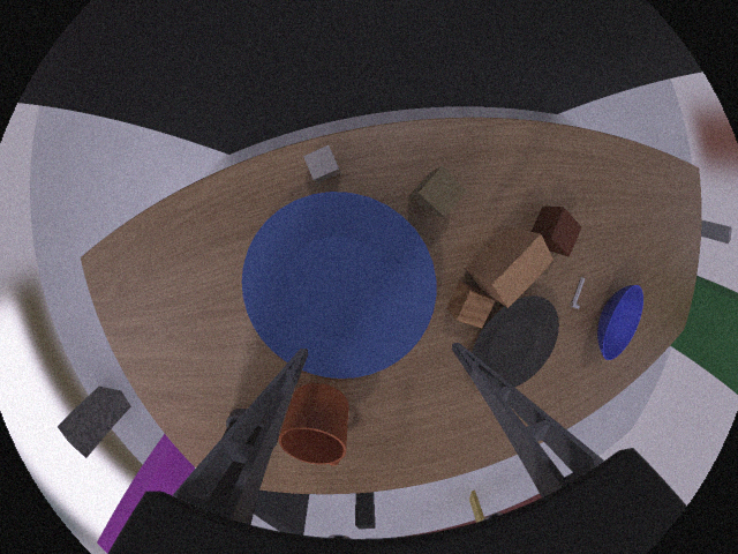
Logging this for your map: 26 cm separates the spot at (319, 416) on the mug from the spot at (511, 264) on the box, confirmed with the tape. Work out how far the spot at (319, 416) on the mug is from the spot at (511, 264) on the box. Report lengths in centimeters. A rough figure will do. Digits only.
26
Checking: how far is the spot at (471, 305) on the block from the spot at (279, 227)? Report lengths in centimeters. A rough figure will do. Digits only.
21
